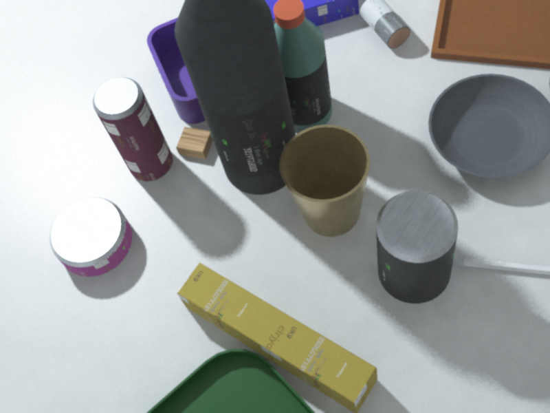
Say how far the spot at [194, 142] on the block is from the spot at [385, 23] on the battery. About 26.7 centimeters.
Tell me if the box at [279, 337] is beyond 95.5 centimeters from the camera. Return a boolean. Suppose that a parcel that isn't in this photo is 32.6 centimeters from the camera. False.
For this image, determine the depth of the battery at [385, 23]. About 92.4 centimeters.
